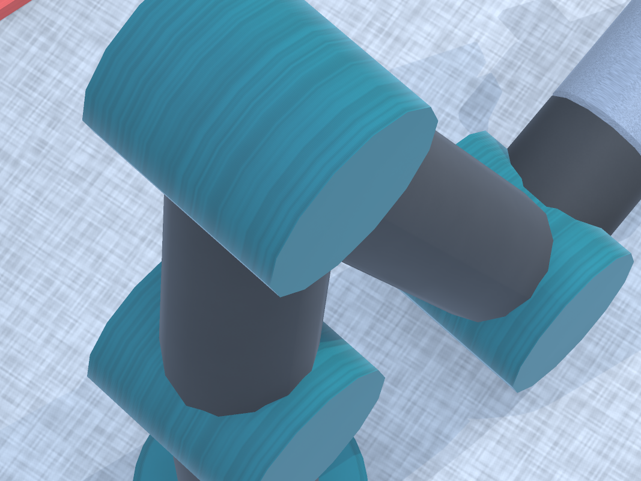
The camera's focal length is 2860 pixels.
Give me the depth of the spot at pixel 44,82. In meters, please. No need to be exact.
About 1.35 metres.
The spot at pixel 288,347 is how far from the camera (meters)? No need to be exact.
Its depth is about 1.02 metres.
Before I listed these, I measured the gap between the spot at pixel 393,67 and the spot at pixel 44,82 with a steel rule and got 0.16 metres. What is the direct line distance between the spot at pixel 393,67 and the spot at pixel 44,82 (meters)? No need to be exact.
Straight line: 0.16 metres.
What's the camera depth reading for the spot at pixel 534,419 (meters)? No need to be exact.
The depth is 1.24 metres.
